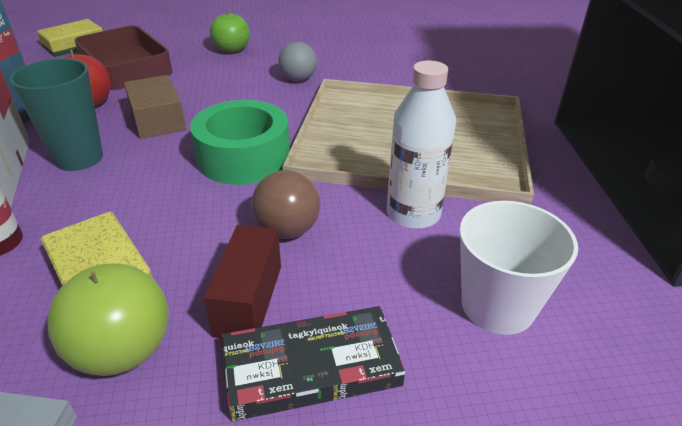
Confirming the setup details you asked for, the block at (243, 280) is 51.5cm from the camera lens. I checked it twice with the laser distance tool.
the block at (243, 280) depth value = 51.5cm
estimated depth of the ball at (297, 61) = 92.6cm
